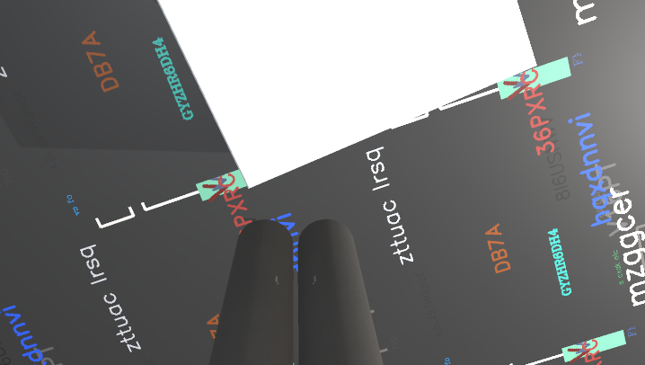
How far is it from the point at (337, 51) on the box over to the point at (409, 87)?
3.8 cm
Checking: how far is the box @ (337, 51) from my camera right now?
25.7 cm
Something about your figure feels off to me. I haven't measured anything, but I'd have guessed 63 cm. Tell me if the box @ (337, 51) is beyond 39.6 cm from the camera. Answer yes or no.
no
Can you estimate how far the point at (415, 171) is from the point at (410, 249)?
5.4 cm
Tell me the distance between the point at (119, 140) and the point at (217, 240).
8.9 cm
